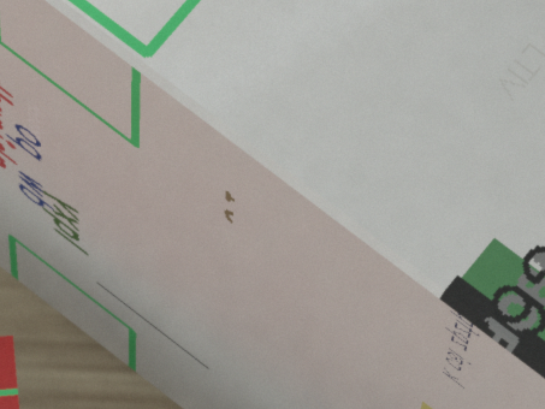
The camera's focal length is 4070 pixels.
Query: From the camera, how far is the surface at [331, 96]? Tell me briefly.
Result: The camera is separated from the surface at [331, 96] by 389mm.
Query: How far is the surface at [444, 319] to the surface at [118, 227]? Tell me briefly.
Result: The surface at [444, 319] and the surface at [118, 227] are 61mm apart.
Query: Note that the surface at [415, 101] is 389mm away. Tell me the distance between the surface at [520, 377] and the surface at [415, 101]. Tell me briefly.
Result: The surface at [520, 377] and the surface at [415, 101] are 28mm apart.
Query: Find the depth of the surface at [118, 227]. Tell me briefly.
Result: In camera coordinates, the surface at [118, 227] has a depth of 438mm.
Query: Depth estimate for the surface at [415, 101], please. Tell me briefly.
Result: The surface at [415, 101] has a depth from the camera of 389mm.
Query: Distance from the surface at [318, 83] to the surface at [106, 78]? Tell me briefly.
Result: A straight line from the surface at [106, 78] to the surface at [318, 83] would be 23mm long.
